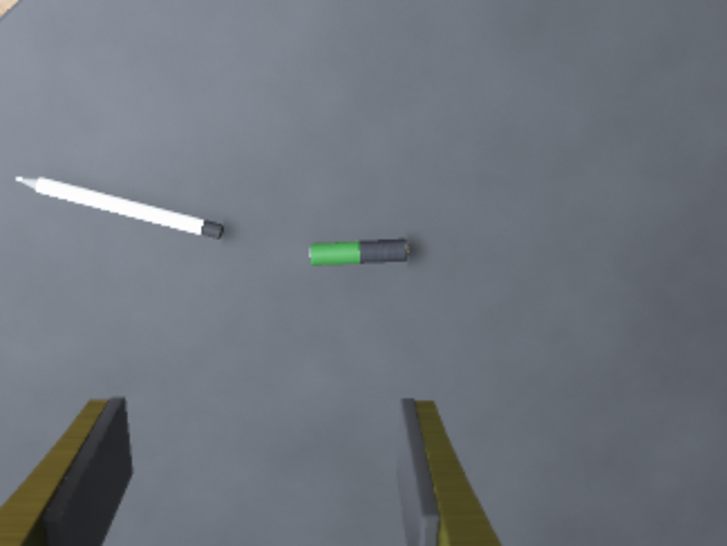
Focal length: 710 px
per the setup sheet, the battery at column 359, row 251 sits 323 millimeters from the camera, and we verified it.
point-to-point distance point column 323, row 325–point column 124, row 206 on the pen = 108 millimeters
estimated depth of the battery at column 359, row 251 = 323 millimeters
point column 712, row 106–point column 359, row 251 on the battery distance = 166 millimeters
